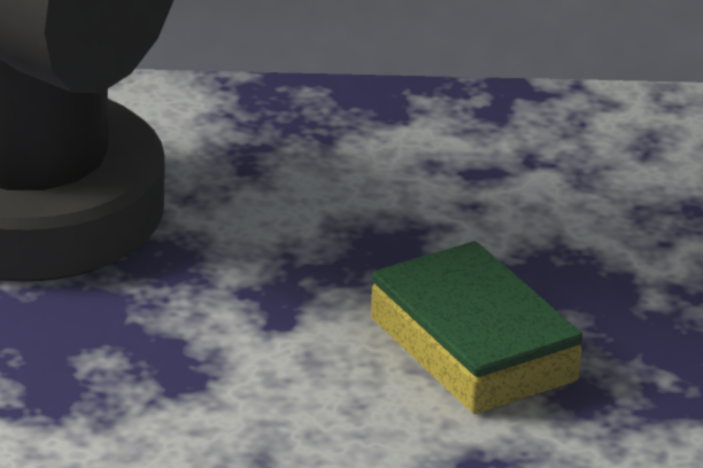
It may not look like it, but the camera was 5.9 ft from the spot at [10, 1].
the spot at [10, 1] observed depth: 5.9 ft
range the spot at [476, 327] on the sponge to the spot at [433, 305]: 0.1 ft
